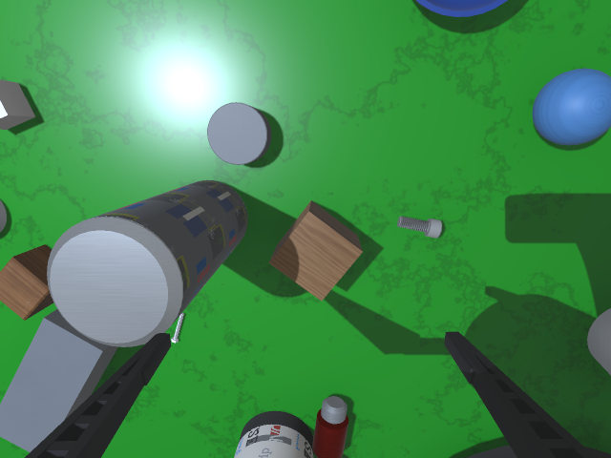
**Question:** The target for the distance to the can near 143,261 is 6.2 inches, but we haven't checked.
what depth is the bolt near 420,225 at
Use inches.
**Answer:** 10.1

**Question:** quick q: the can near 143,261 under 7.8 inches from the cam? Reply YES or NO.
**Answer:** YES

